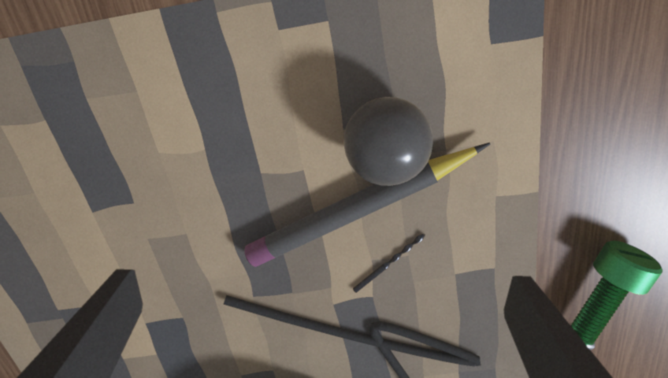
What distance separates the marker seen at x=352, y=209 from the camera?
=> 24.2 centimetres.
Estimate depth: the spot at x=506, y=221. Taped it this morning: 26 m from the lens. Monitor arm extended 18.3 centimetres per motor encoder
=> I think there's been a mix-up: it looks like 26 centimetres, not 26 m.
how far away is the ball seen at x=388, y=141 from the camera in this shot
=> 19.5 centimetres.
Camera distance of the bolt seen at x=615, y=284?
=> 24.8 centimetres.
